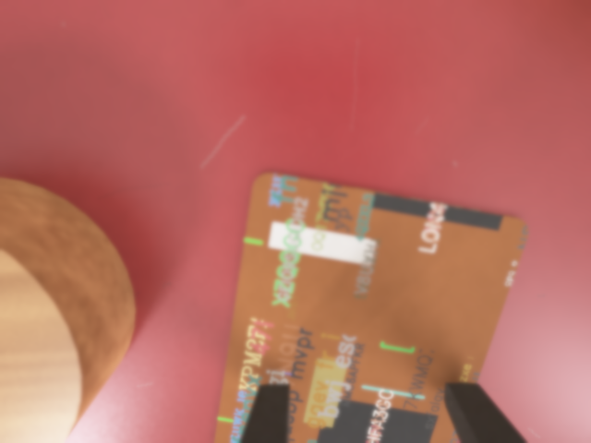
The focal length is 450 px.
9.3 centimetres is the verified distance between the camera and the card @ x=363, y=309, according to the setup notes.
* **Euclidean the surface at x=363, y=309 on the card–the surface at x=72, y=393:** 5.5 centimetres
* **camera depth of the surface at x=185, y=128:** 8.5 centimetres
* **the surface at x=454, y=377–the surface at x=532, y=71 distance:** 6.3 centimetres
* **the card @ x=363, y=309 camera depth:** 9.3 centimetres
